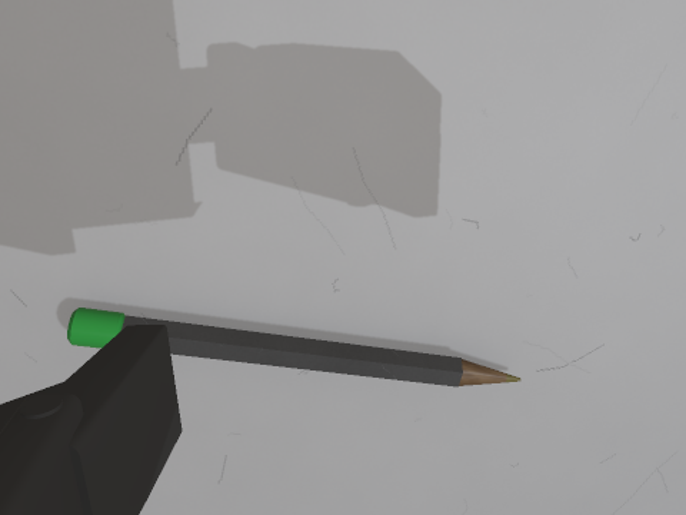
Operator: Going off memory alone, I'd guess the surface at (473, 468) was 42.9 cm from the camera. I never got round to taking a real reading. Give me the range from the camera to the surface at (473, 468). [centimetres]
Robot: 19.3cm.
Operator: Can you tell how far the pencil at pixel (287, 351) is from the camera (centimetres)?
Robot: 16.1cm.
